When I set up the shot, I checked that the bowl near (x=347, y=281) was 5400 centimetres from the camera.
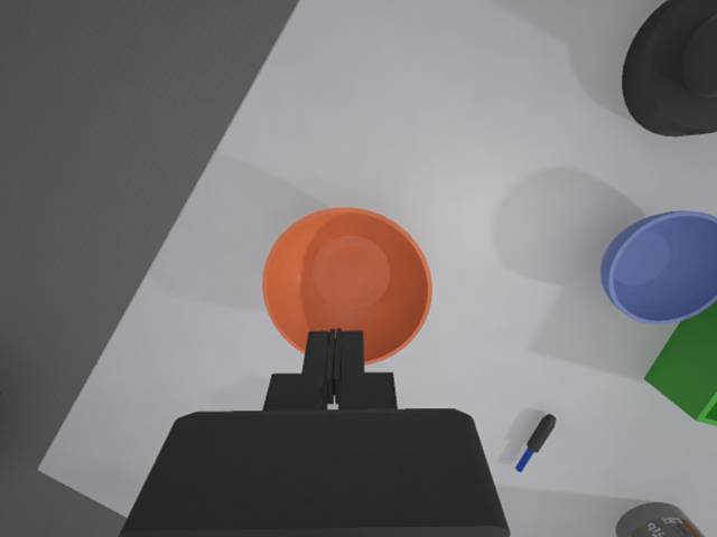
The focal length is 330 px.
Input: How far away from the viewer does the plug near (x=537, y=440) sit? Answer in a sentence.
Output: It's 30.2 centimetres away.
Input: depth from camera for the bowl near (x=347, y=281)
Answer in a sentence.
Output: Roughly 27.2 centimetres. The 5400 centimetres figure must have the wrong number or unit.
